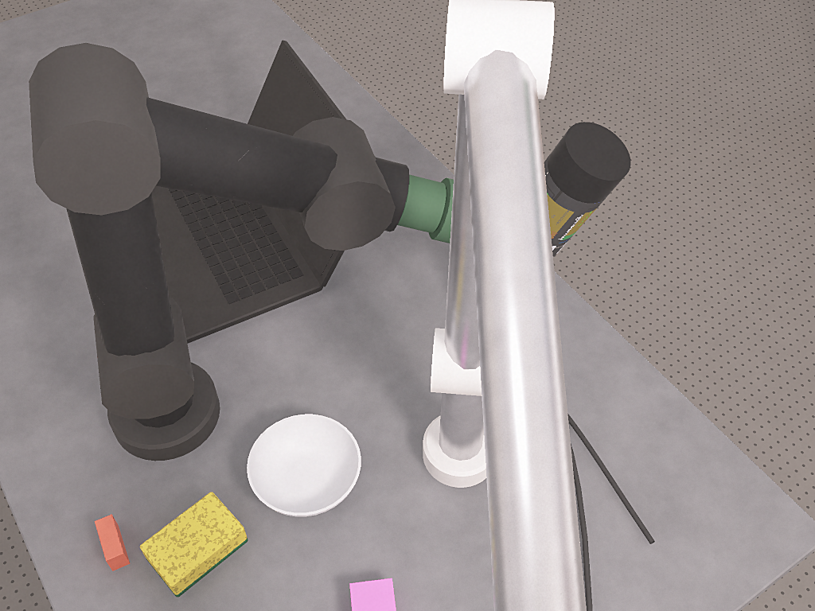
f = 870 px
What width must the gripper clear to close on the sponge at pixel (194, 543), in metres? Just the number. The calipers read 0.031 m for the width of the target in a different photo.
0.068
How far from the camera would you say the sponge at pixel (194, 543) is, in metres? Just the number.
0.944
